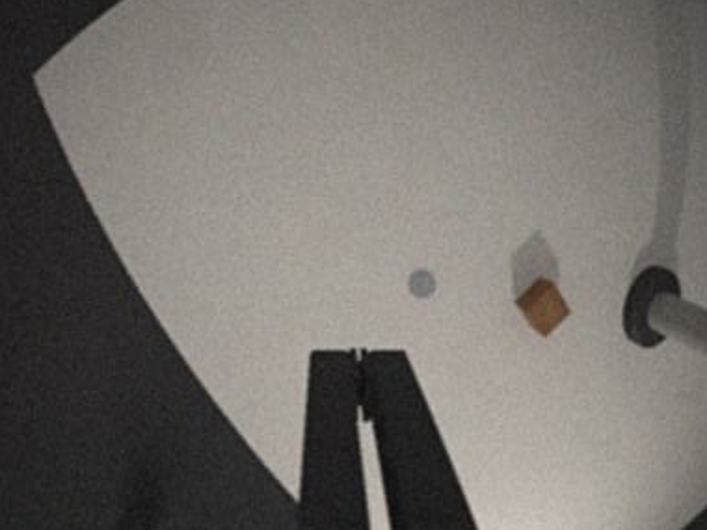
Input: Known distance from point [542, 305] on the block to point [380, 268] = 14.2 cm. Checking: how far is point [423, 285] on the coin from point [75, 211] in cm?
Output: 100 cm.
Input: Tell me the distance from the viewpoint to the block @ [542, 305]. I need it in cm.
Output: 29.7 cm.
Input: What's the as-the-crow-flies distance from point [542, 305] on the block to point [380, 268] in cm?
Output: 14.2 cm.
